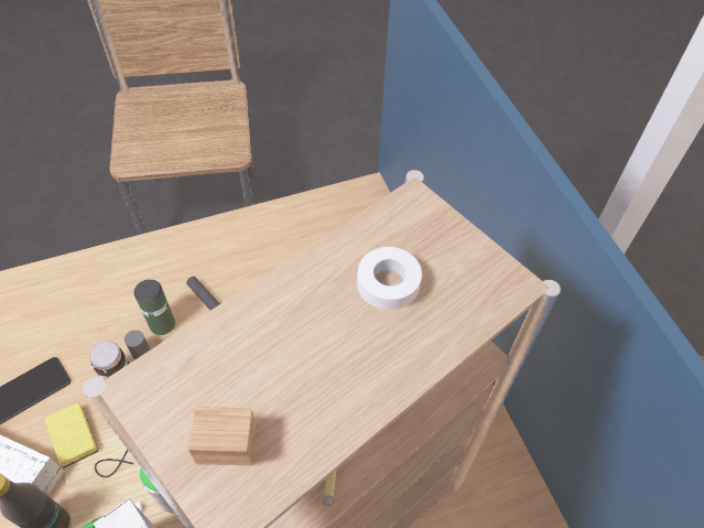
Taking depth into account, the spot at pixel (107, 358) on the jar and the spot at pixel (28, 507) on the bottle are 29.2 cm apart.
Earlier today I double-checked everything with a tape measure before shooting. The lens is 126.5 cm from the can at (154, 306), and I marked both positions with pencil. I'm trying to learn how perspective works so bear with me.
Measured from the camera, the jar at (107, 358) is 120.8 cm away.
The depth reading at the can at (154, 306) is 126.5 cm.
